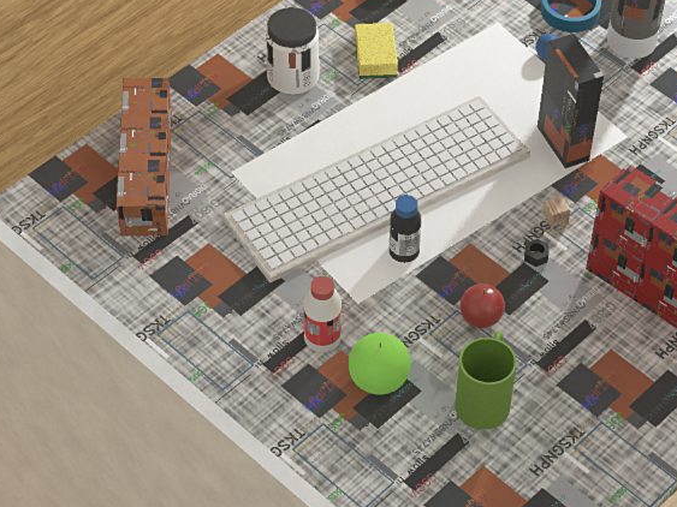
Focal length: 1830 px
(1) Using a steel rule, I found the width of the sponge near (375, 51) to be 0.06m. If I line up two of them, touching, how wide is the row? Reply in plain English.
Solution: It works out to 0.12m.
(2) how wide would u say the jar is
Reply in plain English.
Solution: The jar has a width of 0.08m.
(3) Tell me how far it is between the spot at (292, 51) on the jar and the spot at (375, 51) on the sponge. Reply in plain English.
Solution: The spot at (292, 51) on the jar and the spot at (375, 51) on the sponge are 0.16m apart.
